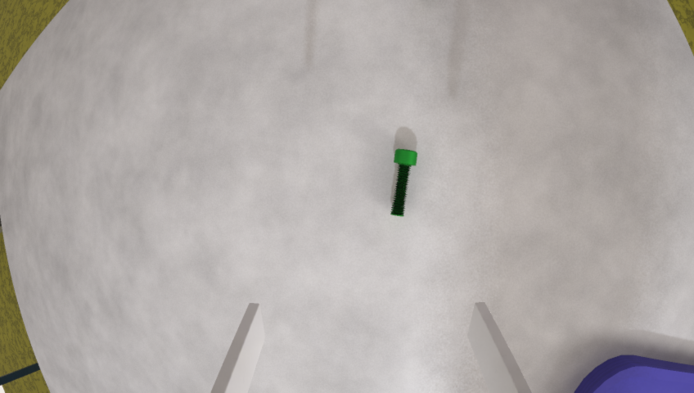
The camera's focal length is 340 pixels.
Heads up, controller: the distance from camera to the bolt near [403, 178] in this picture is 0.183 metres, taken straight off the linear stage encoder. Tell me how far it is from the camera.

It's 0.183 metres away.

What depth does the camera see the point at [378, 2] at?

0.192 metres.

